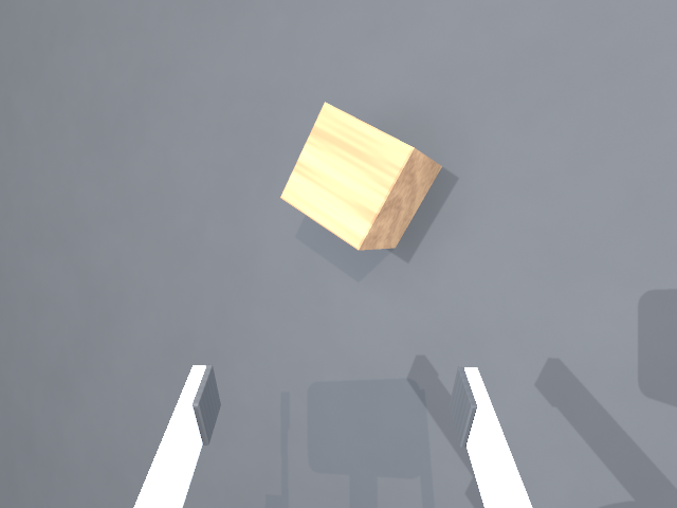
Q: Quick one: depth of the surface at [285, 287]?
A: 27.9 centimetres
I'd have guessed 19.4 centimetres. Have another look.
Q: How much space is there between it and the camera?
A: 27.9 centimetres
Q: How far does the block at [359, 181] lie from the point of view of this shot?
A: 19.1 centimetres
